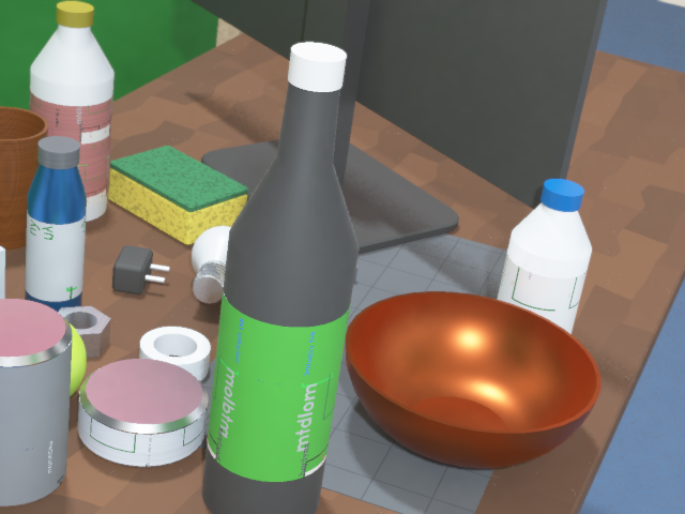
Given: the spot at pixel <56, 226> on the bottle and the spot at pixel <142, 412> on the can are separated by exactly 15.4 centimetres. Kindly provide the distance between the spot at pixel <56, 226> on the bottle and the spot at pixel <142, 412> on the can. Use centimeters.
15.4 centimetres
